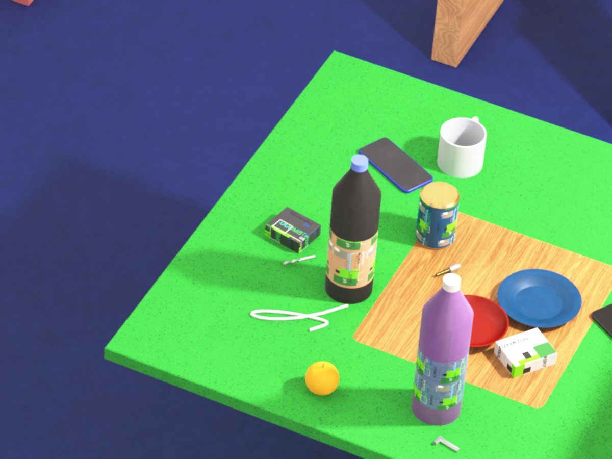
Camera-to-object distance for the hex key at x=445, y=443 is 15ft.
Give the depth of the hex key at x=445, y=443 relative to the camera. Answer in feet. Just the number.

15

